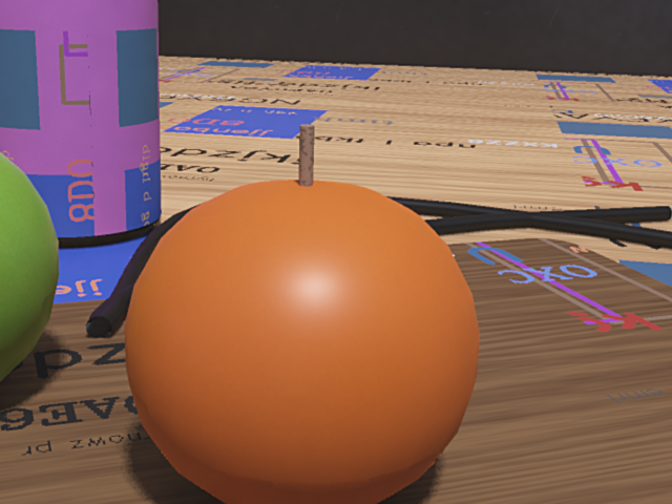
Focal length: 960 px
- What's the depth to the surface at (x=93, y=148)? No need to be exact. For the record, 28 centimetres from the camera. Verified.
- 28 centimetres.
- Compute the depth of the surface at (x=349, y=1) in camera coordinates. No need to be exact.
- Roughly 91 centimetres.
